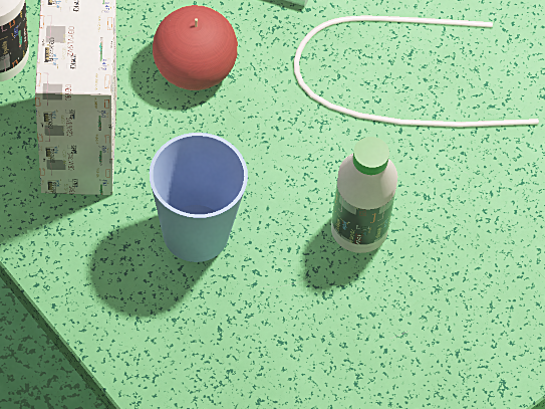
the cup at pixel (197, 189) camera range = 2.21 m
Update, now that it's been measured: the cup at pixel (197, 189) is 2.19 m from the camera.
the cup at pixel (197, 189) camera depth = 2.19 m
